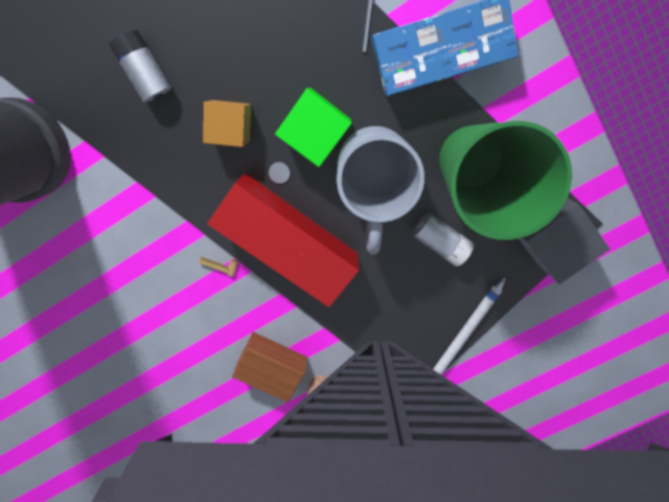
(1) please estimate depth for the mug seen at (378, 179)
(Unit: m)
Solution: The range from the camera to the mug seen at (378, 179) is 0.454 meters.
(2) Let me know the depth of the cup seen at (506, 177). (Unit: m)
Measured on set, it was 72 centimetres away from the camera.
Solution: In camera coordinates, the cup seen at (506, 177) has a depth of 0.72 meters.
